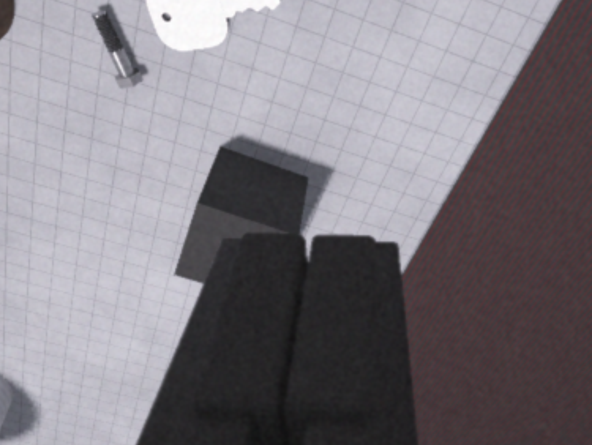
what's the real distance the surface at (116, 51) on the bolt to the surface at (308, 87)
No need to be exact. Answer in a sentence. As the crow flies, the surface at (116, 51) on the bolt to the surface at (308, 87) is 7 cm.
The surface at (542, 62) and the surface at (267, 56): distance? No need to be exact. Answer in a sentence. Between the surface at (542, 62) and the surface at (267, 56), the distance is 72 cm.
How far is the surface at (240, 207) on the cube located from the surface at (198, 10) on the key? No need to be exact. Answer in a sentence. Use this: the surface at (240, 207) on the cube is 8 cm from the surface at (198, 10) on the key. The Euclidean distance from the surface at (240, 207) on the cube to the surface at (198, 10) on the key measures 8 cm.
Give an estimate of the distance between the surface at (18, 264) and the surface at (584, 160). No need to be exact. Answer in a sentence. The segment joining the surface at (18, 264) and the surface at (584, 160) has a length of 92 cm.
